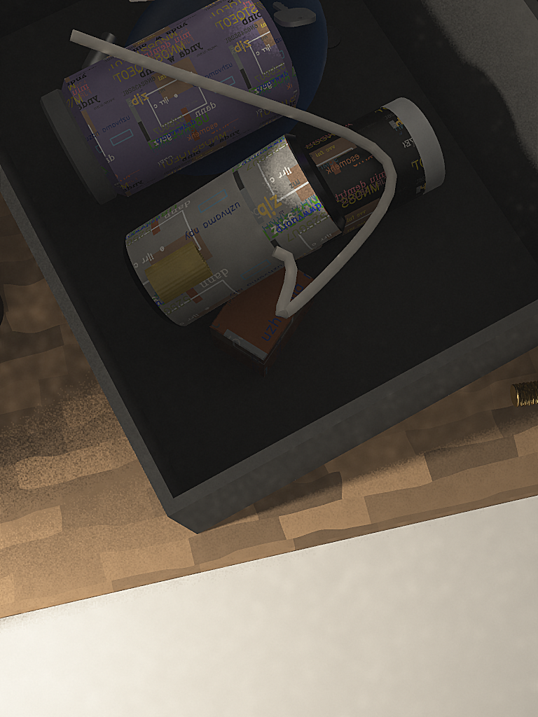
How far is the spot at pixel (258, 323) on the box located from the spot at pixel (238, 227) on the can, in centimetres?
~7.8 centimeters

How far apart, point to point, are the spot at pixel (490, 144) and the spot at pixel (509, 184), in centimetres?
Close to 3 centimeters.

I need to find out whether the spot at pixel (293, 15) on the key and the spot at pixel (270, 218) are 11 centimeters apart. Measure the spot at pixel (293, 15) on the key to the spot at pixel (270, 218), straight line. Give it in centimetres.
It comes to 17.4 centimeters.

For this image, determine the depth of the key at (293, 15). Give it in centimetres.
Somewhere near 58.4 centimeters.

